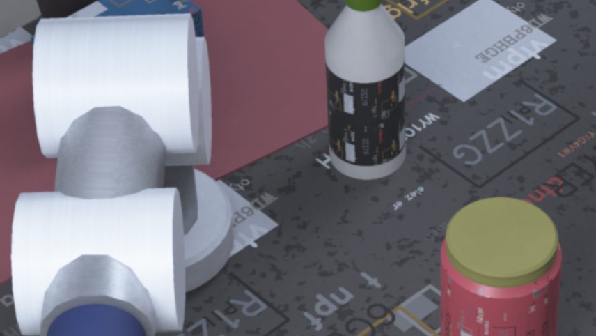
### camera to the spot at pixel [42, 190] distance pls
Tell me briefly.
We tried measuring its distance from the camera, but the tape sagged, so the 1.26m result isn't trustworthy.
I'd estimate 1.65m.

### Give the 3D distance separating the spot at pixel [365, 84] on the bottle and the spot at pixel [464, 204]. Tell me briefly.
roughly 0.13m

